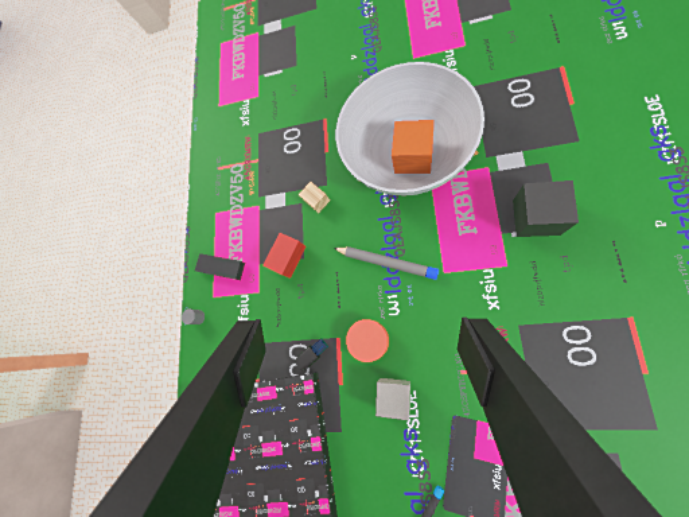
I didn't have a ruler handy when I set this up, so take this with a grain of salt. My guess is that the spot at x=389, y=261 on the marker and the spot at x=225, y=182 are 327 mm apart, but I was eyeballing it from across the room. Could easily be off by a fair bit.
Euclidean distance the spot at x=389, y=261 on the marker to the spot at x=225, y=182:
261 mm
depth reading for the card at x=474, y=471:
311 mm
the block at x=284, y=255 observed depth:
381 mm
